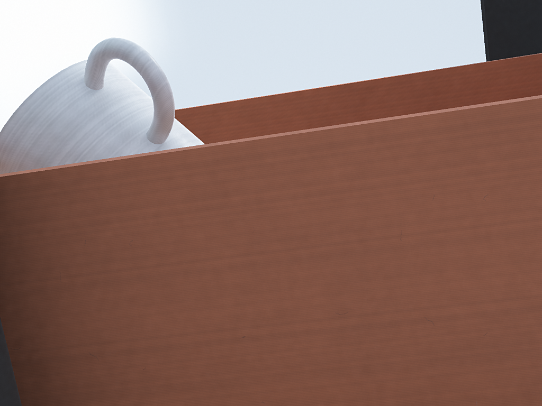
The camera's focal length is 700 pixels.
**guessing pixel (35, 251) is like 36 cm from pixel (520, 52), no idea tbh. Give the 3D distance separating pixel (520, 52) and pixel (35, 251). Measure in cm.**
46.9 cm

